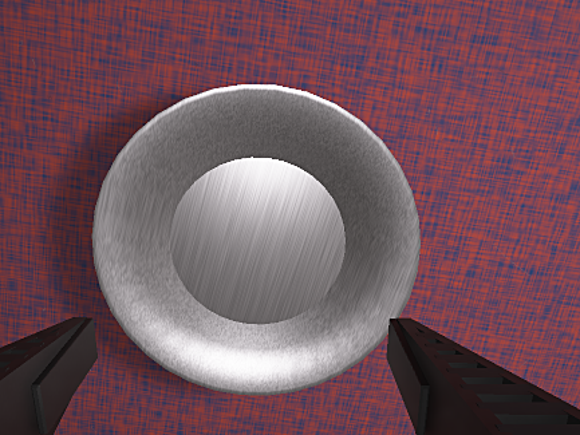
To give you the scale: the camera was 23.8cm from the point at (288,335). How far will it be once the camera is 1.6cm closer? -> 22.2cm
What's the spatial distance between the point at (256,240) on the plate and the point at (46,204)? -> ~10.5cm
